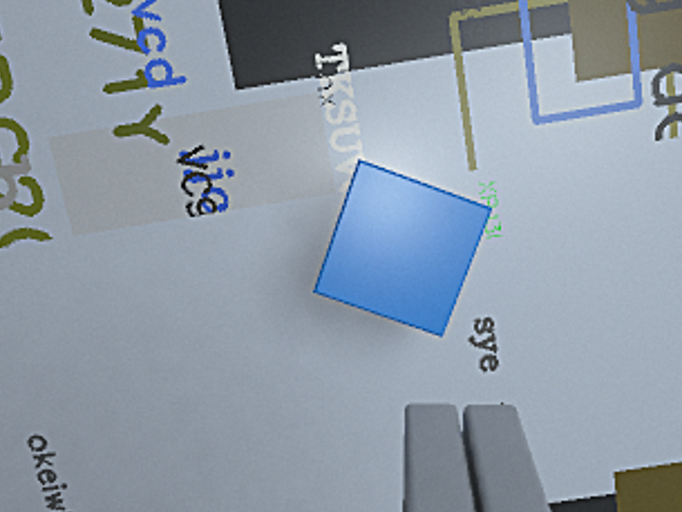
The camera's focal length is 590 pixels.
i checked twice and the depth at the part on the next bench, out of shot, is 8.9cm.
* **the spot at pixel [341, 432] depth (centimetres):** 25
